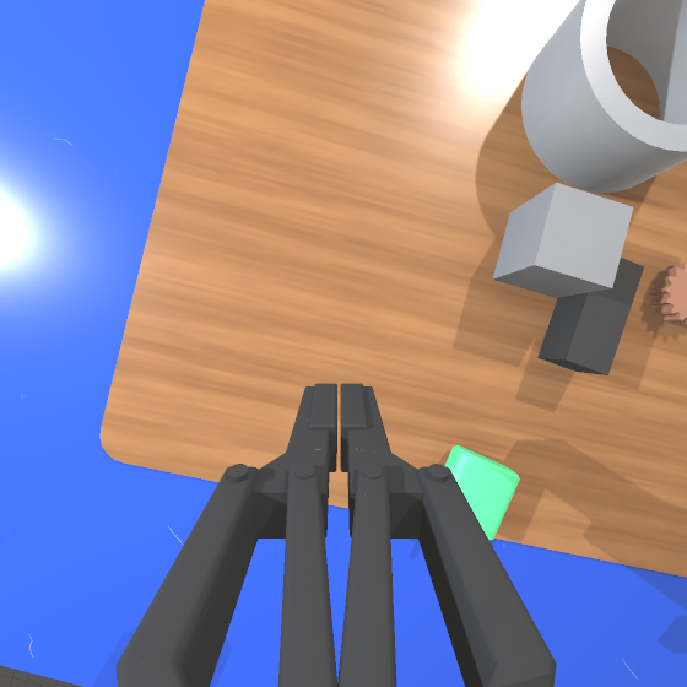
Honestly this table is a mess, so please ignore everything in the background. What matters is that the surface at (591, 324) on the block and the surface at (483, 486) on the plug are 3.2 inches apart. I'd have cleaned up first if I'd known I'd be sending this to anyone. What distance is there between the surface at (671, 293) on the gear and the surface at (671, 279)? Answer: 0.3 inches.
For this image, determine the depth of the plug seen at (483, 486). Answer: 6 inches.
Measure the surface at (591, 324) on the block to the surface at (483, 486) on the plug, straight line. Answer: 3.2 inches.
